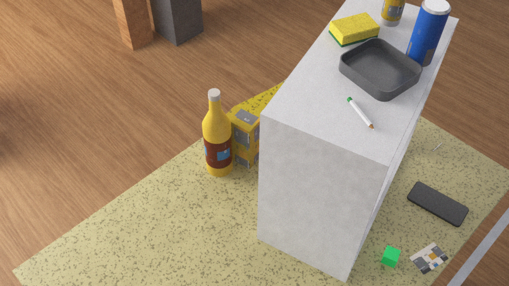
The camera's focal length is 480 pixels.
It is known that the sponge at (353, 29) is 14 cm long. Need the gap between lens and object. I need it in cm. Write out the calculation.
Physical size = 14.0 cm (from the question)
Edges: (331, 35), (376, 23)
Size in the image = √((376 − 331)² + (35 − 23)²) = 47 px
Depth = focal length × physical size ÷ size in the image = 480 × 14.0 ÷ 47 = 143.0 cm
